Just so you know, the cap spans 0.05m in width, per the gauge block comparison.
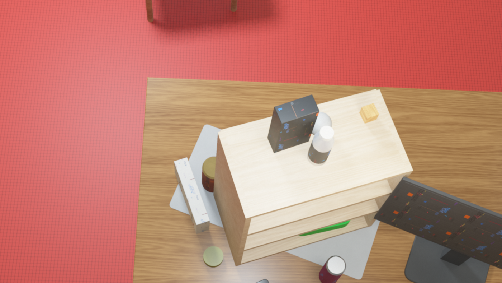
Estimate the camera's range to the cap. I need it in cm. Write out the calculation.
Physical span = 5.0 cm (your figure)
Edge pixels: (203, 256), (223, 256)
Span in pixels = 223 − 203 = 20 px
Focal length ≈ 770 px
Distance = focal length × physical span / span in pixels = 770 × 5.0 / 20 = 192.5 cm
